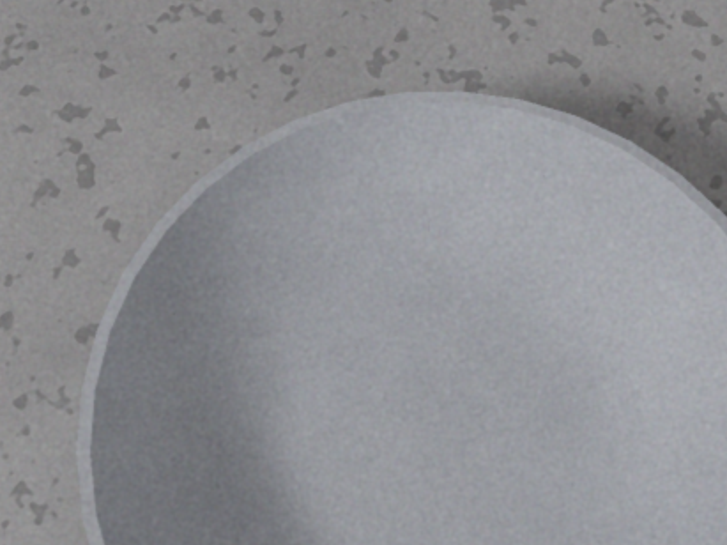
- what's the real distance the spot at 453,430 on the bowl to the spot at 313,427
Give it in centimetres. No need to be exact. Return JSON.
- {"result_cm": 4}
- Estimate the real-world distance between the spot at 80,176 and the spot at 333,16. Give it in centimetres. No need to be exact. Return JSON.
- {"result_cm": 9}
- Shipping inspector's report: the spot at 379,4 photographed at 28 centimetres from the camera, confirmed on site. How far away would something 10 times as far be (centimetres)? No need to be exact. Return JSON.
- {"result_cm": 280}
